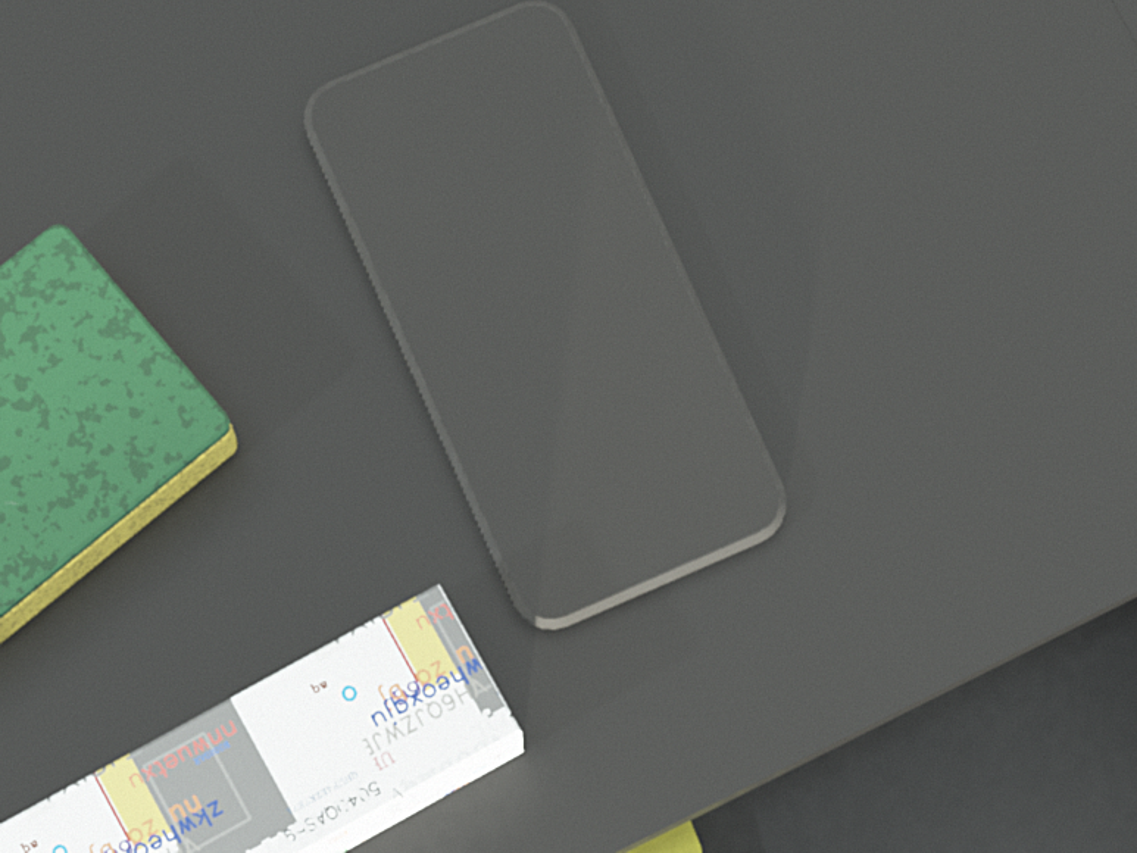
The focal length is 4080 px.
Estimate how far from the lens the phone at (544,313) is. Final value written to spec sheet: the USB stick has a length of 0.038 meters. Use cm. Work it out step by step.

Physical size ≈ 15.8 cm
Endpoints: (427, 42), (664, 583)
Size in the image = √((664 - 427)² + (583 - 42)²) = 591 px
Depth = focal length · physical size / size in the image = 4080 · 15.8 / 591 = 109.1 cm
